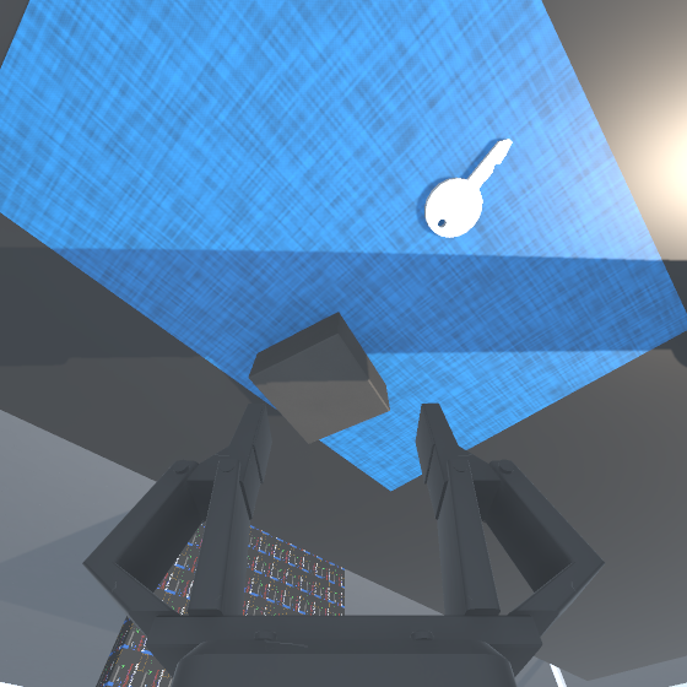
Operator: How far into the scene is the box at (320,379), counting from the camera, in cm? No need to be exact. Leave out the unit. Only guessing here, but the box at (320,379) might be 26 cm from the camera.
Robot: 19
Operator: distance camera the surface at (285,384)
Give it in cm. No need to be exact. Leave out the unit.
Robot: 19
